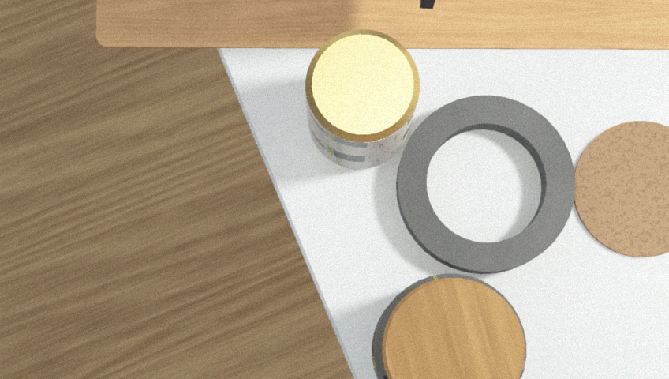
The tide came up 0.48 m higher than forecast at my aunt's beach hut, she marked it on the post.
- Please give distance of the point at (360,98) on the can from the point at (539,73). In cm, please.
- 17.5 centimetres
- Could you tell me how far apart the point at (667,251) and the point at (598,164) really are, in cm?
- 7.1 centimetres
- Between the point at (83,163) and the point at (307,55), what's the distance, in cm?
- 90 centimetres
